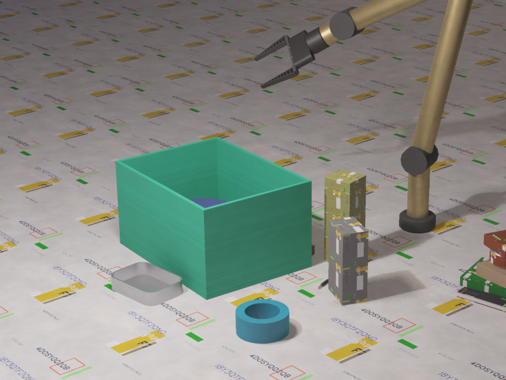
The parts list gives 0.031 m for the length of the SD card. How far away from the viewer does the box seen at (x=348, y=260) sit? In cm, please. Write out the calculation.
Actual size ≈ 19.4 cm
Endpoints: (348, 217), (348, 304)
Size in pixels = 304 − 217 = 87 px
Focal length ≈ 1250 px
Distance = focal length × actual size ÷ size in pixels = 1250 × 19.4 ÷ 87 = 278.7 cm
